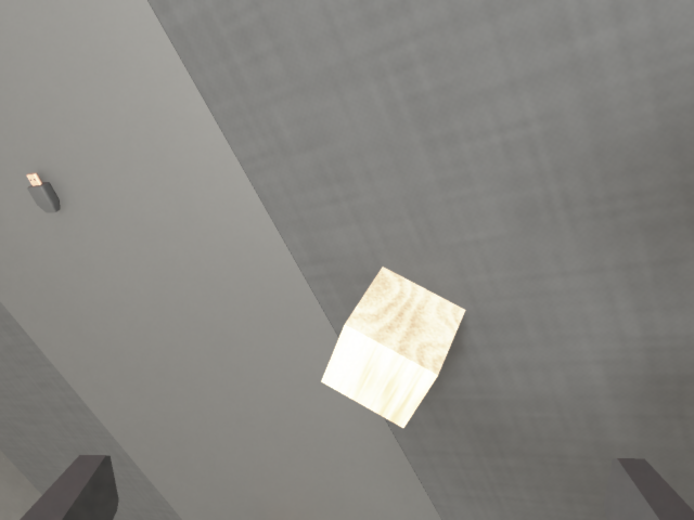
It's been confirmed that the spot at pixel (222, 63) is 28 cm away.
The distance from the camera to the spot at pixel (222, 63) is 28 cm.
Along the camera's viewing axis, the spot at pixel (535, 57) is 21.9 cm out.
